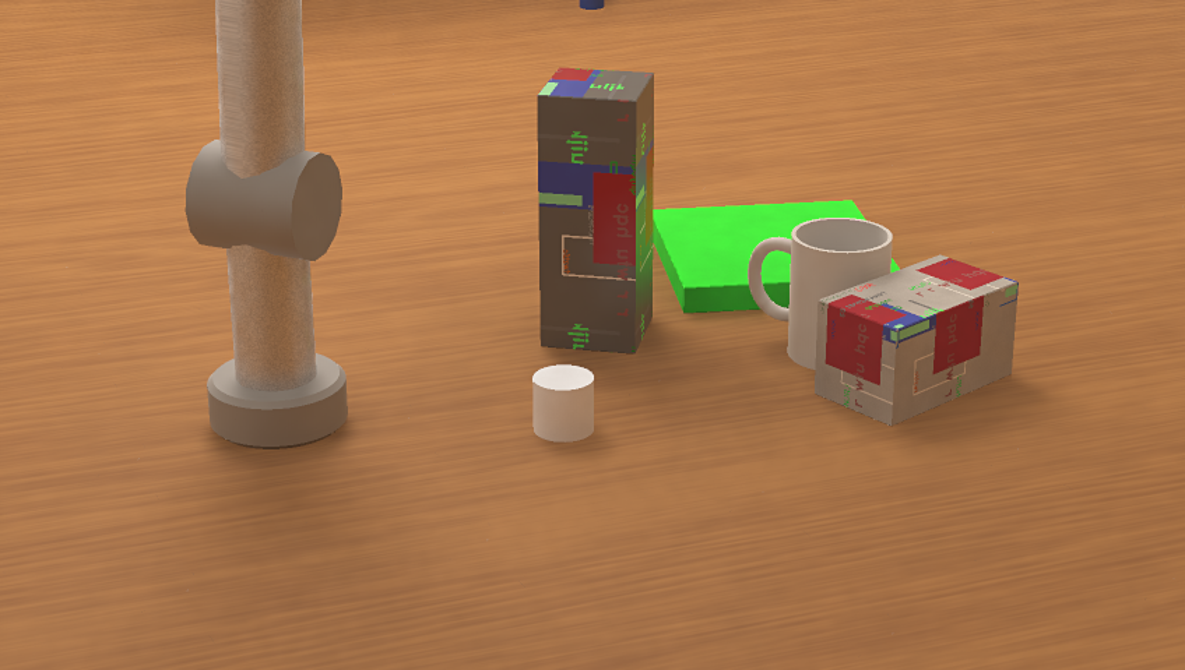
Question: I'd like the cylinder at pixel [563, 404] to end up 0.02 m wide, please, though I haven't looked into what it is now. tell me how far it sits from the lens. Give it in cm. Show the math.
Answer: Physical span ≈ 4.0 cm
Edges: (533, 403), (593, 403)
Apparent span = 593 - 533 = 60 px
Focal length ≈ 2220 px
Depth = focal length * physical span / apparent span = 2220 * 4.0 / 60 = 148.0 cm
